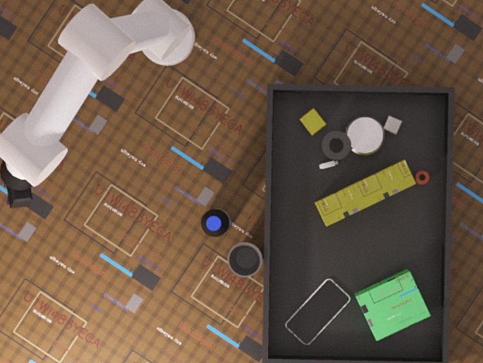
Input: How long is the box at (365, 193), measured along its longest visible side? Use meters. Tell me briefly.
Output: close to 0.2 m
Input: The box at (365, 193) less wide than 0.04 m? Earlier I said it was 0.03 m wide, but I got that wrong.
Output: no
